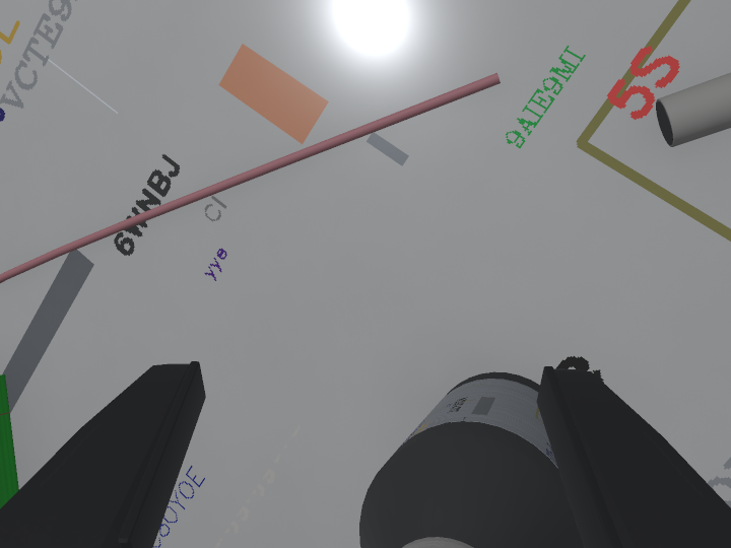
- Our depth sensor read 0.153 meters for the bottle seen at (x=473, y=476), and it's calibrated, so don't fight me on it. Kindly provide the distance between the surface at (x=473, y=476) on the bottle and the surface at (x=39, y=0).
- around 0.36 meters
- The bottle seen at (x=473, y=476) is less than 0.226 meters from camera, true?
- yes
